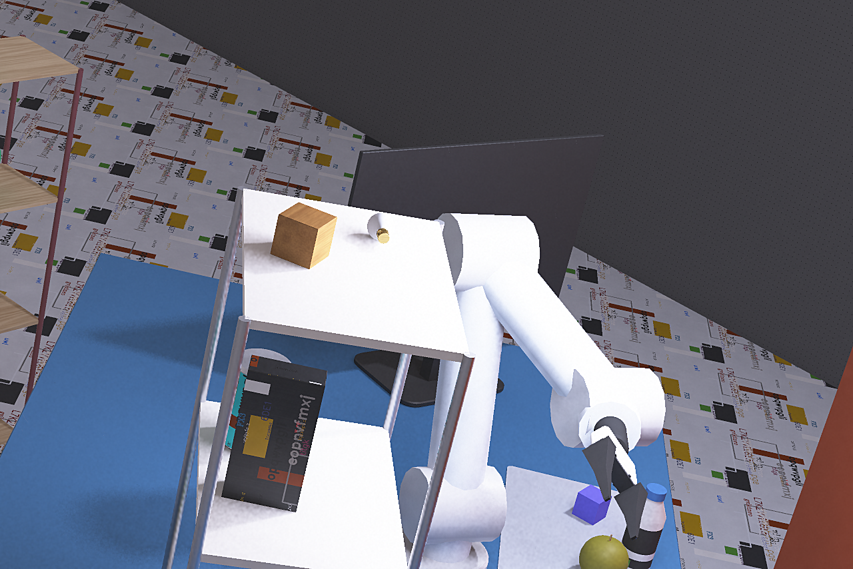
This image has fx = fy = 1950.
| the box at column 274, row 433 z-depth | 2.2 metres |
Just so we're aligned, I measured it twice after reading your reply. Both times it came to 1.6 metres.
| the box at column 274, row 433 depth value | 1.6 metres |
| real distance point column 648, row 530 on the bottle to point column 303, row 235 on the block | 0.7 metres |
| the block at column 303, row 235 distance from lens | 1.6 metres |
